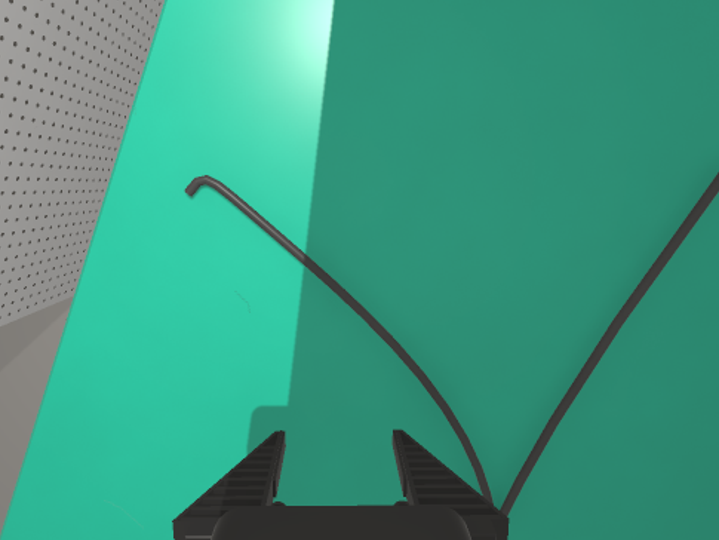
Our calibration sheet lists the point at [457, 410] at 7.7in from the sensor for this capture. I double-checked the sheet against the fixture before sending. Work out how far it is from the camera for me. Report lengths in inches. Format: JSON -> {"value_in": 7.7}
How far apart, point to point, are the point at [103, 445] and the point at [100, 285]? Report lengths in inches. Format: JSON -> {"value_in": 2.9}
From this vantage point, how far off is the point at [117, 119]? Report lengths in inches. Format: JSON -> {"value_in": 30.9}
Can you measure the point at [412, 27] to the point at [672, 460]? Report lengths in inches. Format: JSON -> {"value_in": 8.6}
